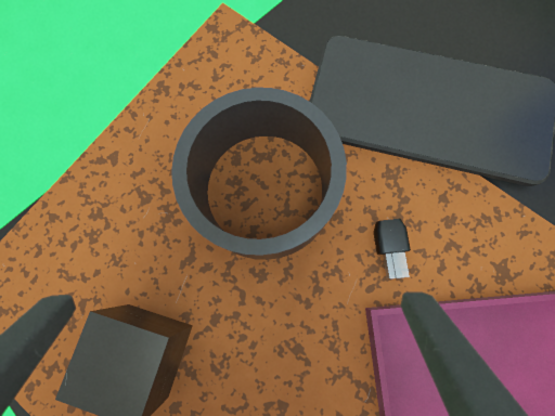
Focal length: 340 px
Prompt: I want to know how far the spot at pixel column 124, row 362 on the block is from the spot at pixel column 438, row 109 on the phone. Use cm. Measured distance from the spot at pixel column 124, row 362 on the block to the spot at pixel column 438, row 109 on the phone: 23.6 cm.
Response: 23.6 cm

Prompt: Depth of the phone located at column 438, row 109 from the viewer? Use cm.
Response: ~22.2 cm

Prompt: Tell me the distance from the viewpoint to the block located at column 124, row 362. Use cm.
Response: ~16.4 cm

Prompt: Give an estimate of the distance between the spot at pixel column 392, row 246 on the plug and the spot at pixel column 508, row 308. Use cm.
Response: ~7.9 cm

